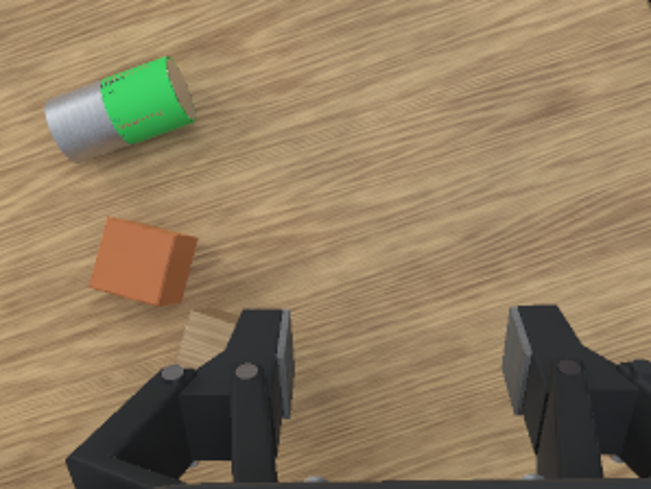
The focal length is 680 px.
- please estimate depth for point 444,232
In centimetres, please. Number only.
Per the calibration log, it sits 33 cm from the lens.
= 33
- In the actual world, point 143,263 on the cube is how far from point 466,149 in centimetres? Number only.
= 16.3
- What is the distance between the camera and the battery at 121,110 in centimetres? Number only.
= 31.8
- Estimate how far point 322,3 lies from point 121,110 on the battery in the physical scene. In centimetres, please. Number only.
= 11.3
